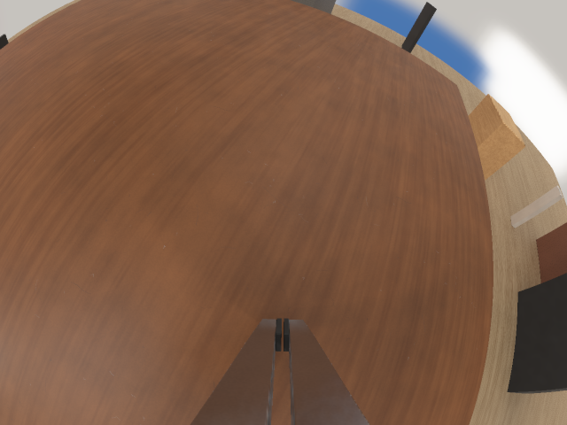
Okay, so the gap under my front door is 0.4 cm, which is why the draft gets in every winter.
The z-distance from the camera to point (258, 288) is 12.4 cm.
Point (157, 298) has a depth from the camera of 10.9 cm.
